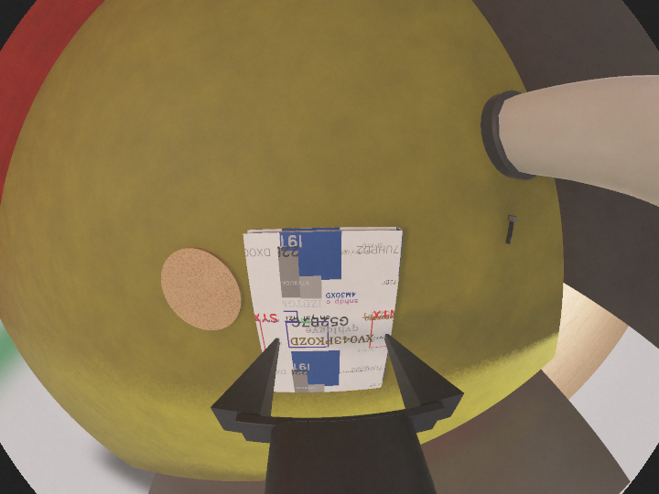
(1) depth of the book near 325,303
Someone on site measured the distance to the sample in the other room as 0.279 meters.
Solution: 0.2 meters
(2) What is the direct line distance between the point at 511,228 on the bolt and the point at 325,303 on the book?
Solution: 0.202 meters
